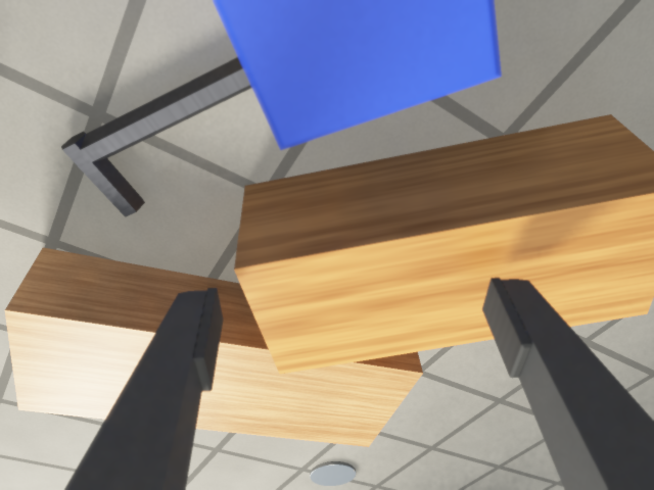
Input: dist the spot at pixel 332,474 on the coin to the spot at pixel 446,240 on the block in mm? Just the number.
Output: 193
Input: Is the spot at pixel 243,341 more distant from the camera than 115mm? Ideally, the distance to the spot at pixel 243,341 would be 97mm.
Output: Yep.
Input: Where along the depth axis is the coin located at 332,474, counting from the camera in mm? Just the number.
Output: 257
